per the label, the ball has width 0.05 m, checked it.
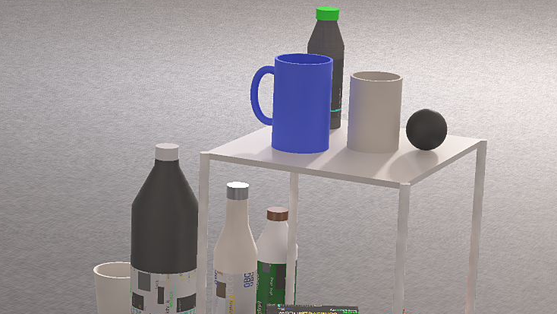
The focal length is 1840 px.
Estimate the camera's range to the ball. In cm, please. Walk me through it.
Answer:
Actual span = 5.0 cm (your figure)
Edge pixels: (406, 129), (446, 129)
Span in the image = 446 - 406 = 40 px
Distance from the camera = focal length * actual span / span in the image = 1840 * 5.0 / 40 = 230.0 cm
